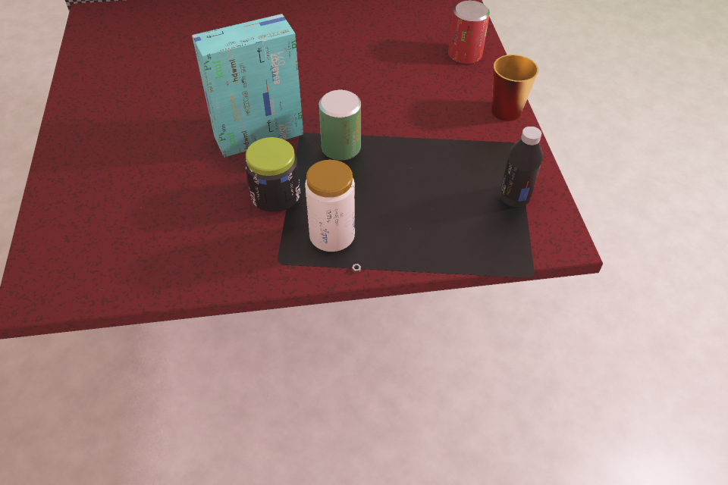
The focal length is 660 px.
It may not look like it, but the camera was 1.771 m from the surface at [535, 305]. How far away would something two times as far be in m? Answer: 3.542
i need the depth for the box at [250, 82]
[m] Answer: 1
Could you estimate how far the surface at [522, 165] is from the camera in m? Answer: 0.956
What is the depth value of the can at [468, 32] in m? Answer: 1.194
